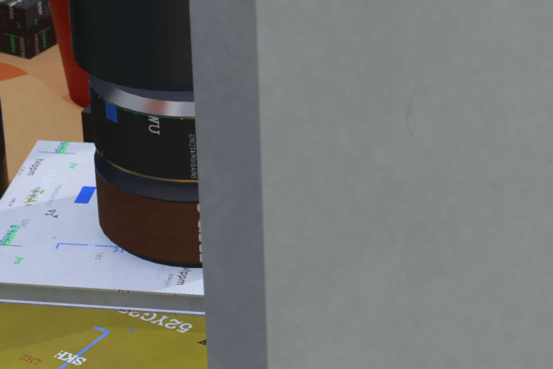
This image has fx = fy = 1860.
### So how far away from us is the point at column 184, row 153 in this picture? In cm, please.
68.5 cm

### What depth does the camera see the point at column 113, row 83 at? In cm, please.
69.6 cm

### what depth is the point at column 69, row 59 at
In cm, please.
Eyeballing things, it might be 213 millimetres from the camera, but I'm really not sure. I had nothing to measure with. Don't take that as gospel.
94.1 cm

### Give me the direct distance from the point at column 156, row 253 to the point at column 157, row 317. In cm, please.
2.6 cm

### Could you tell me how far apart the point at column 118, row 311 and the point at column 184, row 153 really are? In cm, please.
6.7 cm

